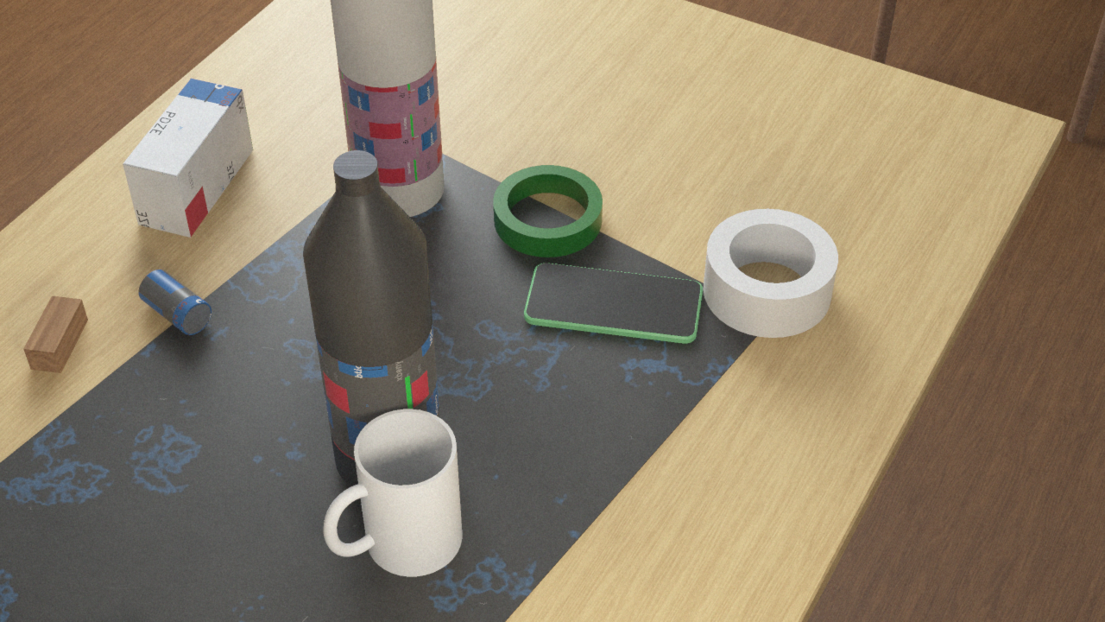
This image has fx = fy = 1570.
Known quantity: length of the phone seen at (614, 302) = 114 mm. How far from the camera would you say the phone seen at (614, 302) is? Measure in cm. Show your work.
Real size ≈ 11.4 cm (from the question)
Opposite edges: (529, 292), (698, 313)
Apparent size = sqrt((698 - 529)^2 + (313 - 292)^2) = 170 px
Distance = focal length * real size / apparent size = 1570 * 11.4 / 170 = 105.3 cm
